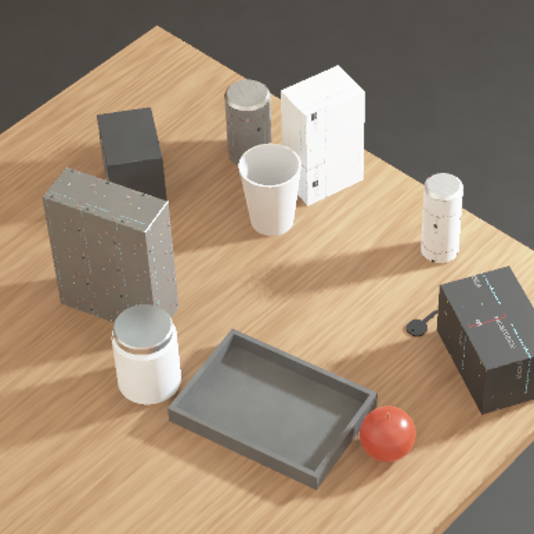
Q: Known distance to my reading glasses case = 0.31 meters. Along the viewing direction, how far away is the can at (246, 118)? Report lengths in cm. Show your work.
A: Real size ≈ 9.6 cm
Edges: (246, 80), (250, 146)
Size in the image = √((250 − 246)² + (146 − 80)²) = 66 px
Focal length ≈ 1820 px
Distance from the camera = focal length × real size / size in the image = 1820 × 9.6 / 66 = 264.7 cm
